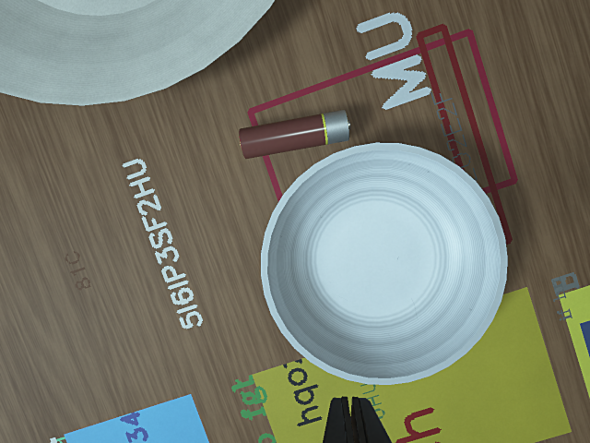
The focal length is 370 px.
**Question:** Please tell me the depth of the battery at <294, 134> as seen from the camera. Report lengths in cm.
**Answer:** 16.6 cm

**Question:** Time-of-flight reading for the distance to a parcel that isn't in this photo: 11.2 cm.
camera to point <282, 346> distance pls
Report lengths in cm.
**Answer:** 18.9 cm

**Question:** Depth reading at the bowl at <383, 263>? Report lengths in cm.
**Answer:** 18 cm

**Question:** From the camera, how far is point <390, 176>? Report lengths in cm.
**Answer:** 17.1 cm

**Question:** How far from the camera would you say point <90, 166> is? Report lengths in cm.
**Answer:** 18.5 cm

